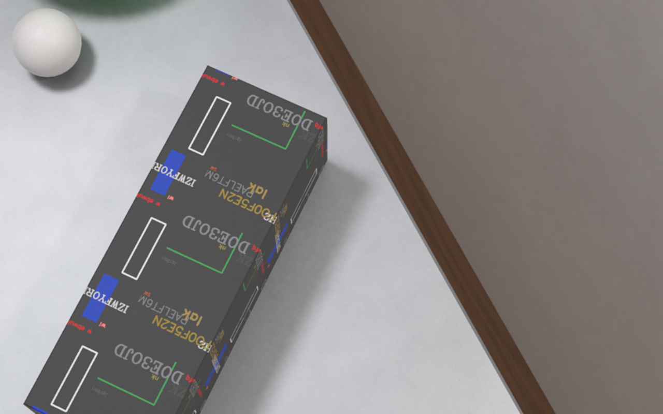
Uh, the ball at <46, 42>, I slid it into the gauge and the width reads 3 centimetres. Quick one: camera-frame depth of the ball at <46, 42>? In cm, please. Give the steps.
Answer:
Actual size ≈ 3.0 cm (your figure)
Edges: (12, 42), (81, 42)
Size in the image = 81 − 12 = 69 px
Focal length ≈ 1360 px
Depth = focal length × actual size ÷ size in the image = 1360 × 3.0 ÷ 69 = 59.1 cm
